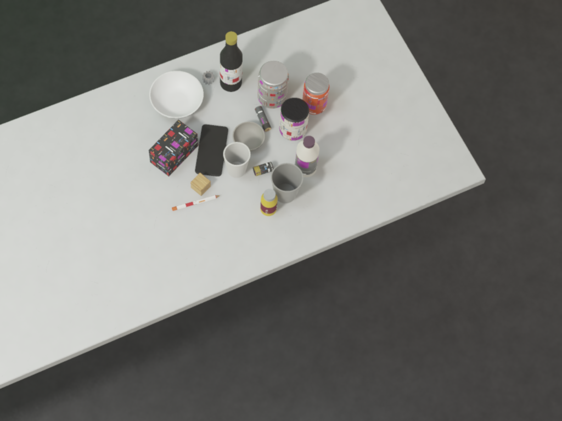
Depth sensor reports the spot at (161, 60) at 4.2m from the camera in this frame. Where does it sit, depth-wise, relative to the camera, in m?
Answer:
4.2
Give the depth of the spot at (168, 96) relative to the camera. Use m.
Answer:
3.3
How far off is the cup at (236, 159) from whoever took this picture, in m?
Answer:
3.2
